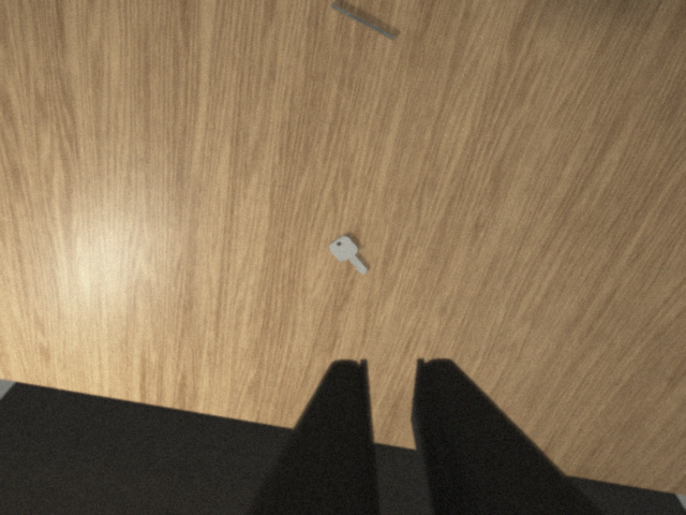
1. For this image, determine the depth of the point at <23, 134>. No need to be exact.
about 36 cm
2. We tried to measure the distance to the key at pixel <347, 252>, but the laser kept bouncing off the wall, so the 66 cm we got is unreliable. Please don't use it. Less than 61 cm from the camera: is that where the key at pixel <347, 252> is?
yes
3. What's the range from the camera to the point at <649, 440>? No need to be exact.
about 51 cm
